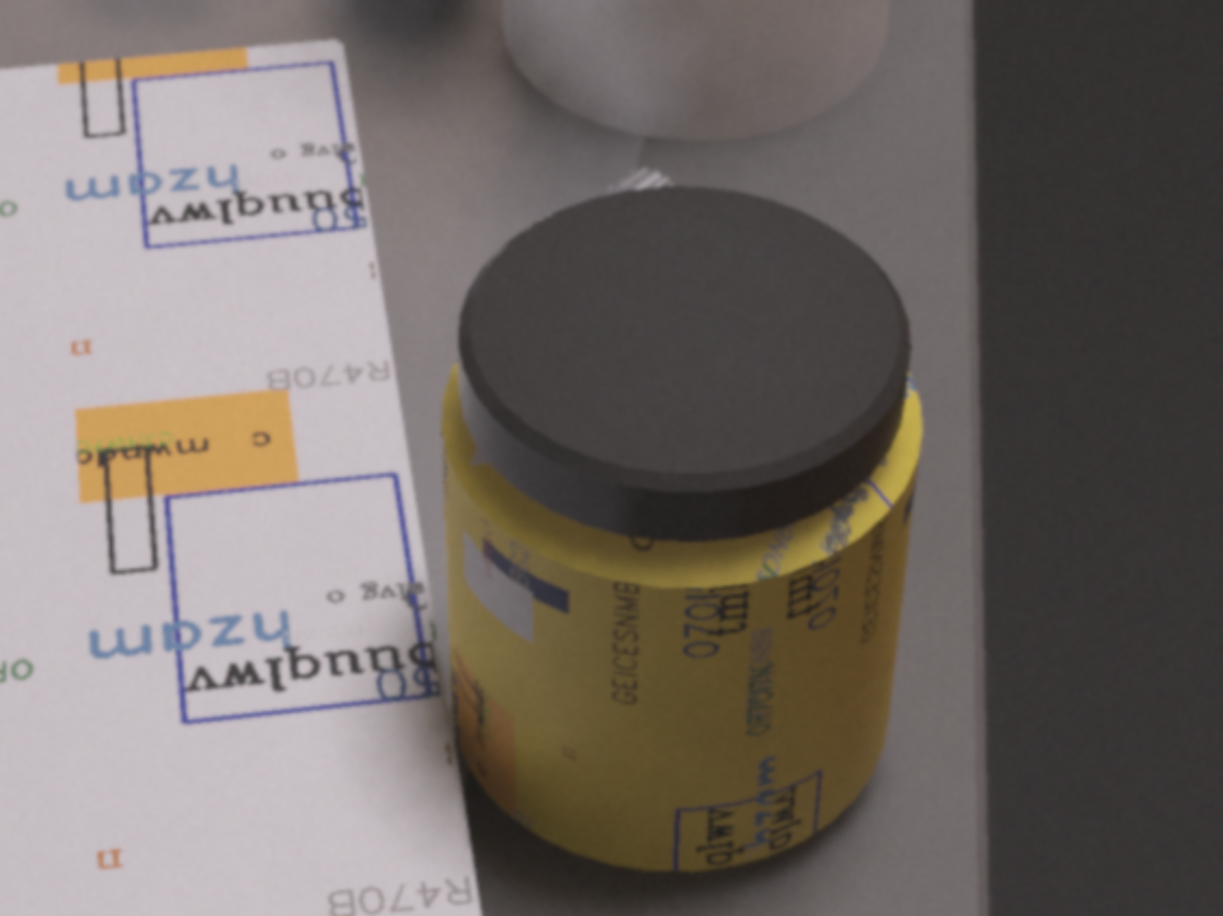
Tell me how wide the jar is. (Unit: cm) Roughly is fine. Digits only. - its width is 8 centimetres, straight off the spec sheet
8
